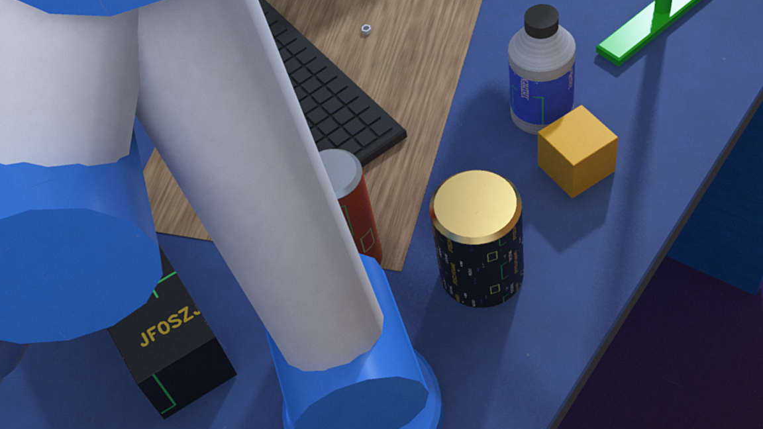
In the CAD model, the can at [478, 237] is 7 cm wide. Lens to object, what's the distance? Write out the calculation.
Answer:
True span ≈ 7.0 cm (as stated)
Edges: (434, 240), (522, 236)
Span in pixels = √((522 − 434)² + (240 − 236)²) = 88 px
Focal length ≈ 1000 px
Distance from the camera = focal length × true span ÷ span in pixels = 1000 × 7.0 ÷ 88 = 79.5 cm
